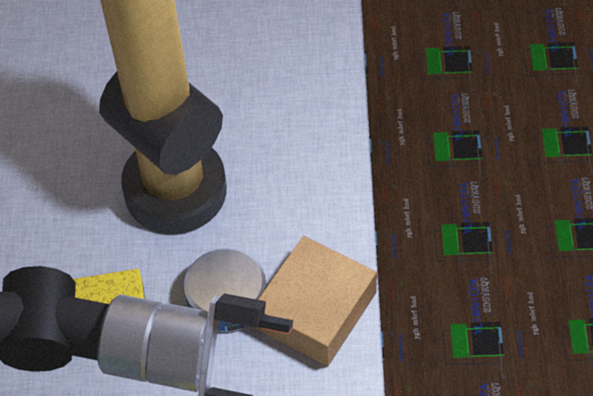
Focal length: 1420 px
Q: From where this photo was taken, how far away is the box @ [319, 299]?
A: 1.43 m
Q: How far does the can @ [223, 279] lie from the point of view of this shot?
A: 1.46 m
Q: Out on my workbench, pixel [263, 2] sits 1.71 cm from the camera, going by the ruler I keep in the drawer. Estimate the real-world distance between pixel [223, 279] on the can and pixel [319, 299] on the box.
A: 0.1 m
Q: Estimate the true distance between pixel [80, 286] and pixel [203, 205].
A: 0.16 m
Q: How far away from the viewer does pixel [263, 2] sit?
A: I think there's been a mix-up: it looks like 1.71 m, not 1.71 cm.
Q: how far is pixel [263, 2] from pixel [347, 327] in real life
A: 0.47 m
